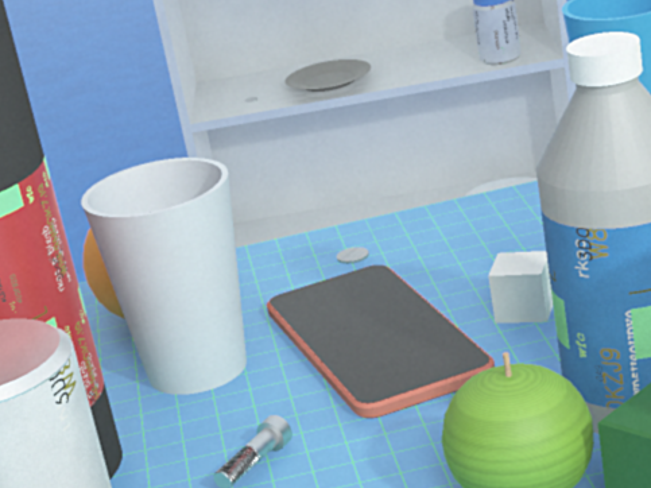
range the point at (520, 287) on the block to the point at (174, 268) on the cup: 0.177 m
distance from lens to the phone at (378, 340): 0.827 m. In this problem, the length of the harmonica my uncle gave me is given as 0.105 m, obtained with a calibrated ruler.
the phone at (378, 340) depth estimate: 0.827 m
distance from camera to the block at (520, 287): 0.827 m
